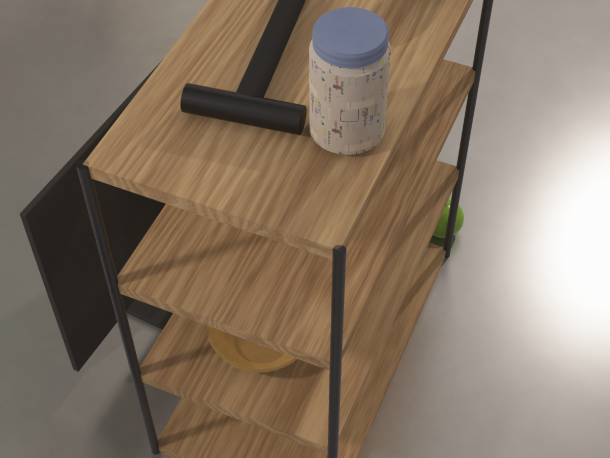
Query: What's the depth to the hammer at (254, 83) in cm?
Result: approximately 92.3 cm
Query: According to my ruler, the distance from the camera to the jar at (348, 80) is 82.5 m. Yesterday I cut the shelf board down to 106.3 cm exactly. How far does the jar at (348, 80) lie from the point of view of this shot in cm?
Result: Roughly 82.5 cm. The 82.5 m figure must have the wrong number or unit.
